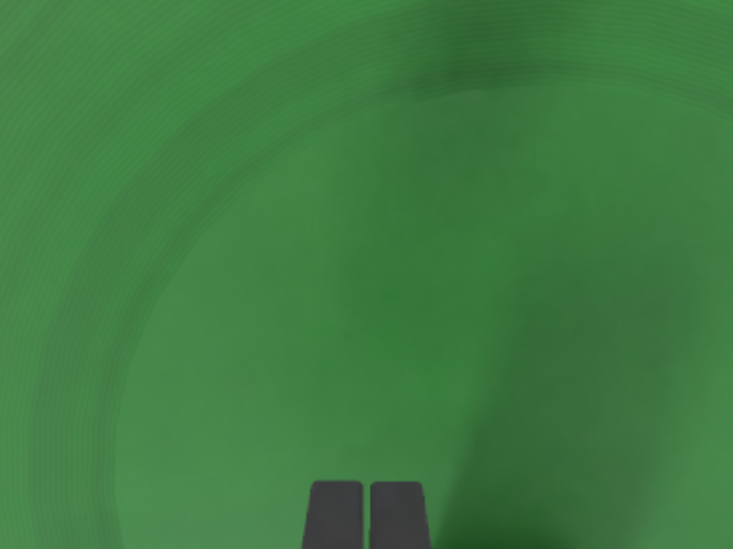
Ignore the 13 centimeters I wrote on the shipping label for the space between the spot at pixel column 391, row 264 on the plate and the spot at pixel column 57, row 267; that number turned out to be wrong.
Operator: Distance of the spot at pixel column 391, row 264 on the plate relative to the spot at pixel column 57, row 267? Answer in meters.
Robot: about 0.058m
